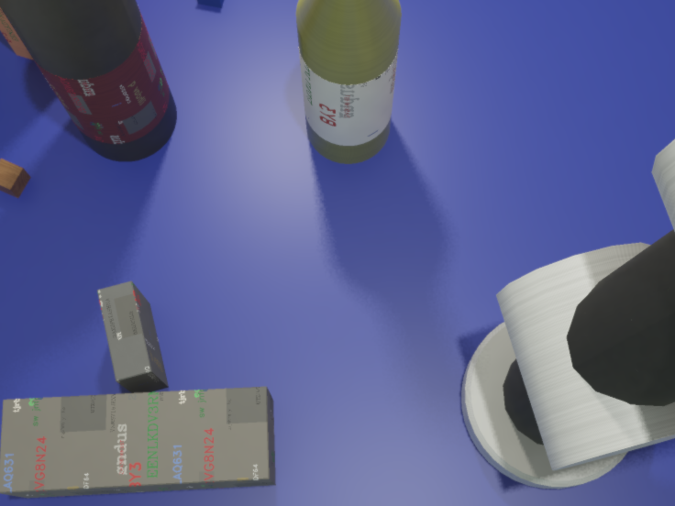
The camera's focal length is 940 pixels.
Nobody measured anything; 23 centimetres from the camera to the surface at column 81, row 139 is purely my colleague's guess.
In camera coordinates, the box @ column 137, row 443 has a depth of 70 centimetres.
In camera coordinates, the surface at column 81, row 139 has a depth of 85 centimetres.
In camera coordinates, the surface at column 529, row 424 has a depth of 69.4 centimetres.
